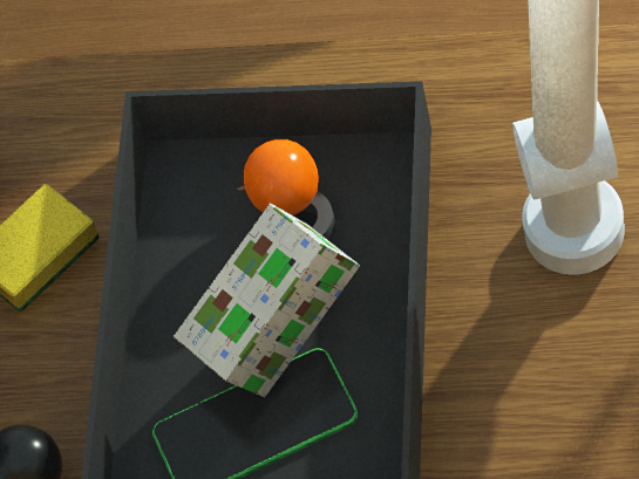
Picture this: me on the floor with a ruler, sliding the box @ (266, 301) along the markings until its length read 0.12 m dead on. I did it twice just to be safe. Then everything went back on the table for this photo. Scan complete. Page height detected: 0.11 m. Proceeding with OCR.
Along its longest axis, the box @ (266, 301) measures 0.12 m.
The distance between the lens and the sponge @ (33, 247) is 1.88 m.
